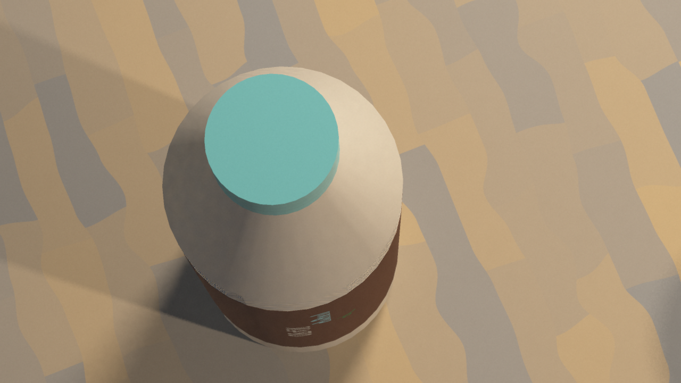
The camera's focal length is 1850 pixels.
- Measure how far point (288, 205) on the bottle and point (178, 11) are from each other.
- around 19.3 cm
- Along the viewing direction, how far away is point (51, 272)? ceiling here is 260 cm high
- around 57.7 cm
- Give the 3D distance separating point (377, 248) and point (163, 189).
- around 5.6 cm
